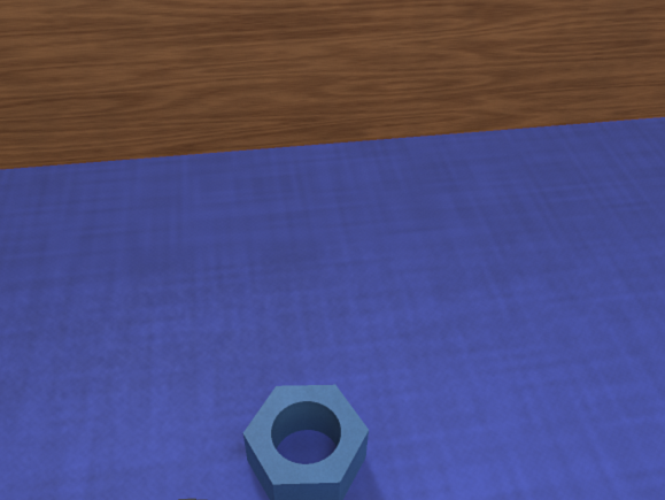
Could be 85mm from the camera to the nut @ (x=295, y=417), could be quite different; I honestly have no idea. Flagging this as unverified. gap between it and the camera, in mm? 206mm
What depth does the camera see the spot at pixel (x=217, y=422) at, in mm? 214mm
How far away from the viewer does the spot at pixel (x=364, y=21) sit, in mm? 652mm
